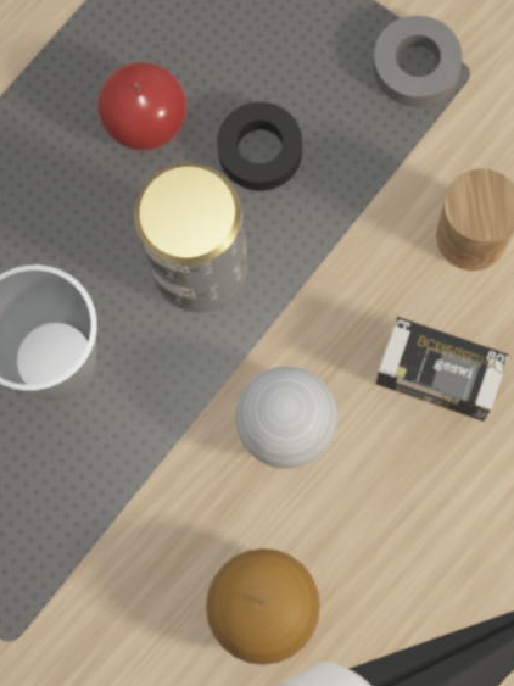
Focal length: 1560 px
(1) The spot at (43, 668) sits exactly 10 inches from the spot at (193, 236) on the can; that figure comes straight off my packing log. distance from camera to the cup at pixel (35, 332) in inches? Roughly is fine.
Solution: 36
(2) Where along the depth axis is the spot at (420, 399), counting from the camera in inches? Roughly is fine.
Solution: 35
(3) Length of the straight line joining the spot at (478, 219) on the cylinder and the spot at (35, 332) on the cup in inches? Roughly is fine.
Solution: 10
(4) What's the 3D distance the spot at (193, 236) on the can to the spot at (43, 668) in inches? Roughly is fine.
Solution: 10
